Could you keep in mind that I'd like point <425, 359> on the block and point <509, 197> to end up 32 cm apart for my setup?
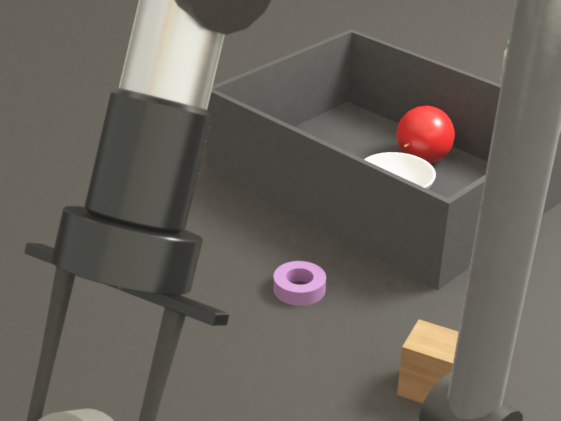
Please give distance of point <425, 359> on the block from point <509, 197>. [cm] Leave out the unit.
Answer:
32.9
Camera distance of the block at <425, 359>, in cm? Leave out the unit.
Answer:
95.6
